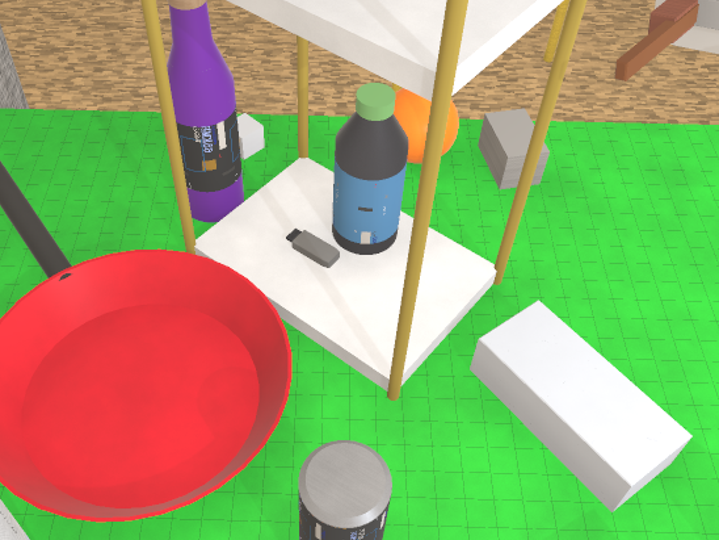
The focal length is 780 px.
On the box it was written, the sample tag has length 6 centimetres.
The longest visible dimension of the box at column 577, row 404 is 15 centimetres.
